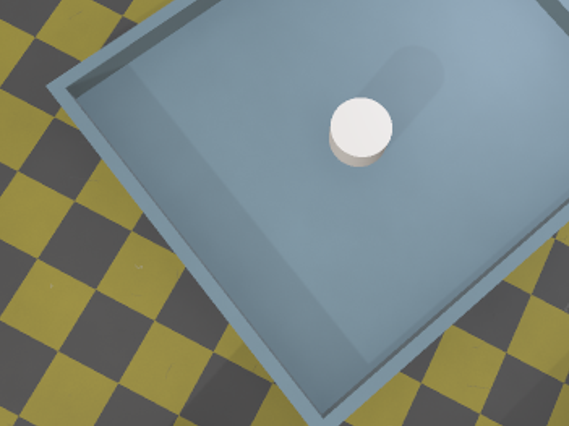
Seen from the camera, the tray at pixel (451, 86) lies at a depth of 0.323 m.
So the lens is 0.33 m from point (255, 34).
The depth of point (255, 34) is 0.33 m.
